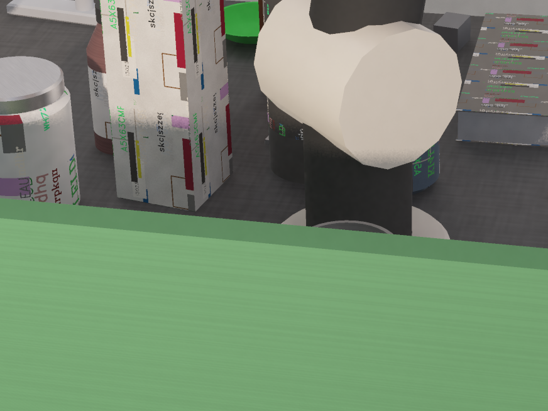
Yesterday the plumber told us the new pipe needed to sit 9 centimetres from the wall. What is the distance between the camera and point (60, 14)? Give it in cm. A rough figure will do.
183 centimetres.
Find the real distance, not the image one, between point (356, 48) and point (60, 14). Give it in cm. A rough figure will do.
65 centimetres.
